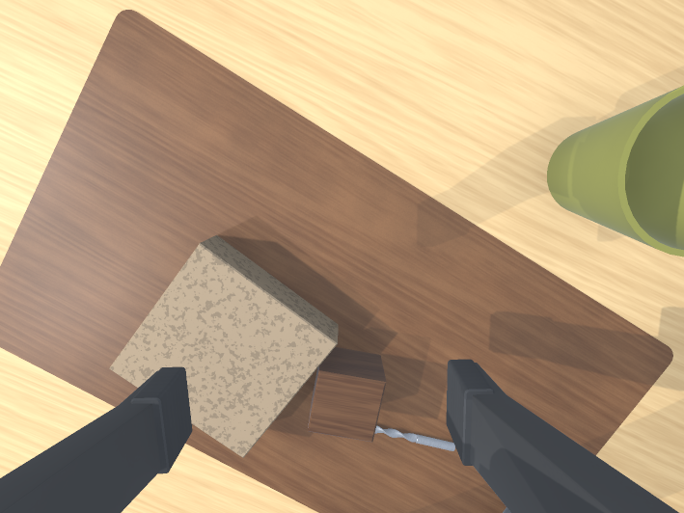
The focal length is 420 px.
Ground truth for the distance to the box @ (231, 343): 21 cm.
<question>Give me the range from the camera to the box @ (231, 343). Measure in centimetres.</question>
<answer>21</answer>
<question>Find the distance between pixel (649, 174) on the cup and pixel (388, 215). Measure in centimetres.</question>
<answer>13</answer>
